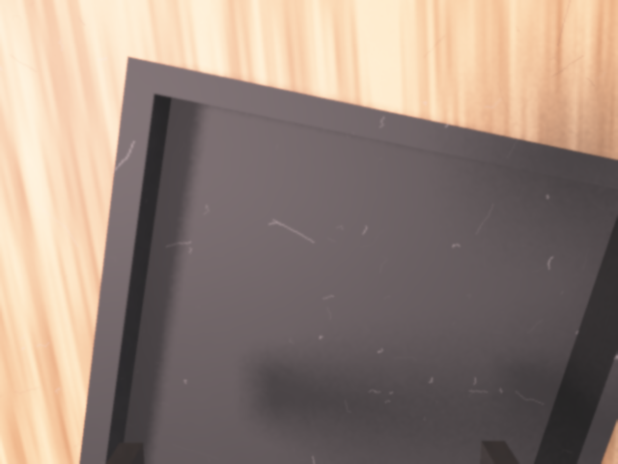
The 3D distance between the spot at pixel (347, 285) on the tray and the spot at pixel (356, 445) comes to 5.4 centimetres.
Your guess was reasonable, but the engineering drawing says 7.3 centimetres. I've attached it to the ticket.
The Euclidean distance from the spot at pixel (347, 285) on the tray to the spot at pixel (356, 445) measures 7.3 centimetres.
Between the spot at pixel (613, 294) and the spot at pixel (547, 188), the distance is 4.8 centimetres.
